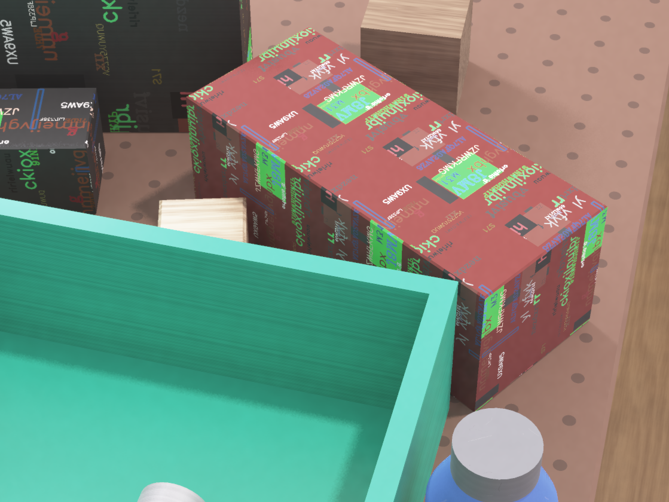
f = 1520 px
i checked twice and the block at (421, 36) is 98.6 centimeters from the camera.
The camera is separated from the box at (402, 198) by 83.2 centimeters.
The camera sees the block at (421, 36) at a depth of 98.6 centimeters.
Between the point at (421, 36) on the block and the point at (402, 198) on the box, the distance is 19.1 centimeters.
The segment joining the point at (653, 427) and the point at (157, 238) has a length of 118.9 centimeters.
